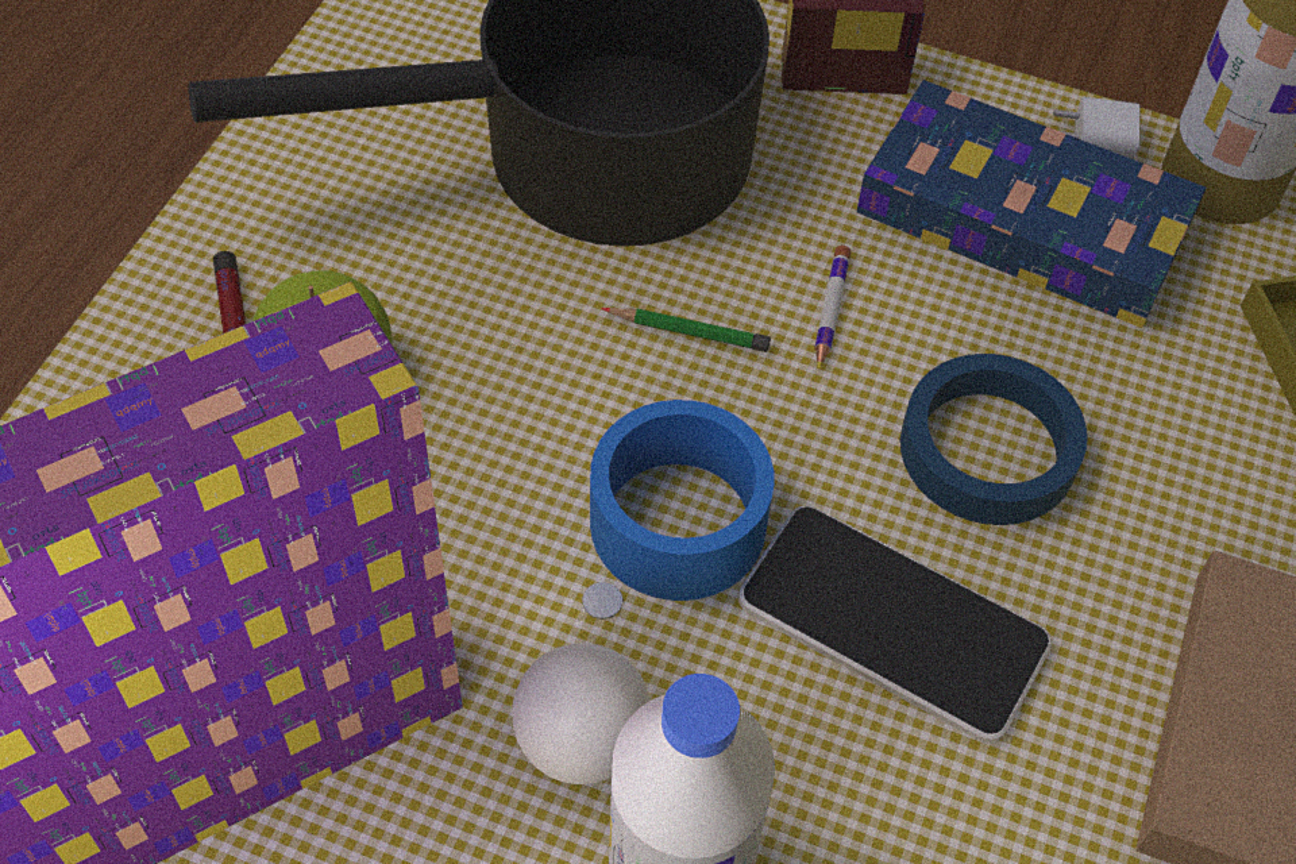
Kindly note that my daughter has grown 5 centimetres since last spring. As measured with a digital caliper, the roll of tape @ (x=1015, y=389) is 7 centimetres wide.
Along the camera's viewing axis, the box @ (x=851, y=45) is 76 centimetres out.
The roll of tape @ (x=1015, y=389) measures 7 centimetres across.
